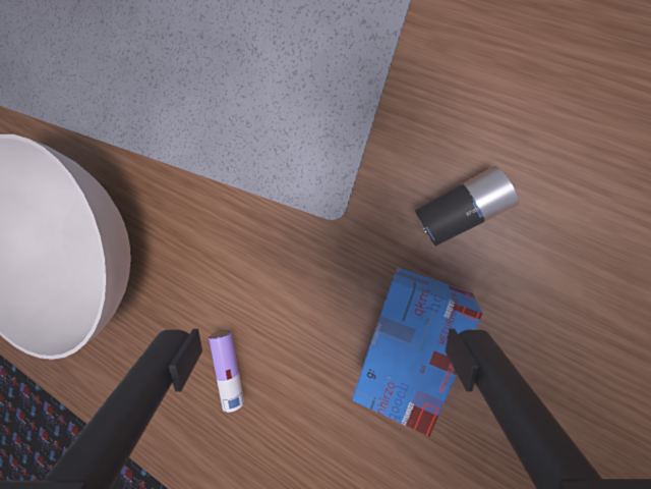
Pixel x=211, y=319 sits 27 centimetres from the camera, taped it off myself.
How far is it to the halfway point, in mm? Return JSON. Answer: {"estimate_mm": 135}
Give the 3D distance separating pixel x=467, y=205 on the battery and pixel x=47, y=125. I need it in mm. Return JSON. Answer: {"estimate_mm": 380}
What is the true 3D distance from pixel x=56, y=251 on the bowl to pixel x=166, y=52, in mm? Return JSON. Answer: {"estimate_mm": 227}
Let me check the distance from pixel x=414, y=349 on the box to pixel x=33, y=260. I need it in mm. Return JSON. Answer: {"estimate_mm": 370}
